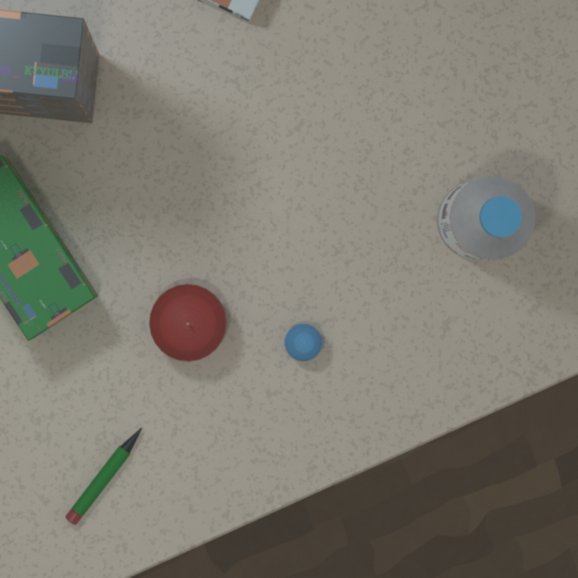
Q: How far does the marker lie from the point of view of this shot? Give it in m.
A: about 1.93 m
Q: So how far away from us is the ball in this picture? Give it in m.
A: about 1.91 m
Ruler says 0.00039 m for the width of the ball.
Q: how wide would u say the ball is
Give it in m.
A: That 0.00039 m doesn't fit this picture. I'd estimate 0.03 m.
